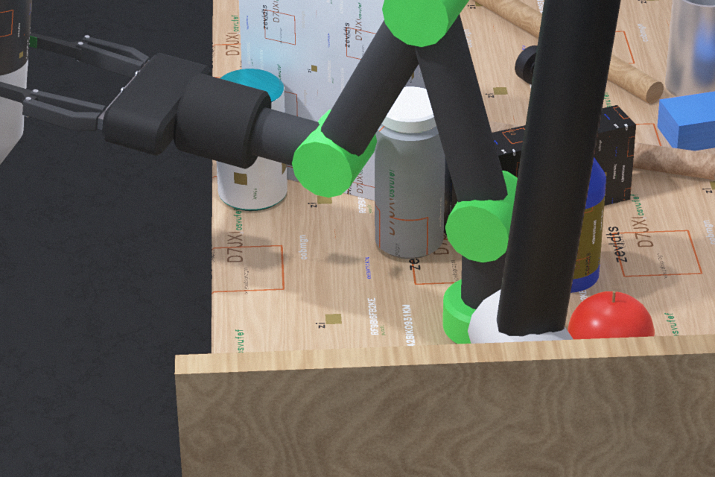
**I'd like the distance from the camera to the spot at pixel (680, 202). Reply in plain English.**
The camera is separated from the spot at pixel (680, 202) by 2 meters.

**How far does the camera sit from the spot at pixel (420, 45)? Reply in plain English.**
The z-distance from the camera to the spot at pixel (420, 45) is 1.7 meters.

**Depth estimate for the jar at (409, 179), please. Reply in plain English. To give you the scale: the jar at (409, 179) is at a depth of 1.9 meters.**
Along the camera's viewing axis, the jar at (409, 179) is 1.9 meters out.

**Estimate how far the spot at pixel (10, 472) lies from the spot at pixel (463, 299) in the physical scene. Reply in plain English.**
The distance from the spot at pixel (463, 299) to the spot at pixel (10, 472) is 1.1 meters.

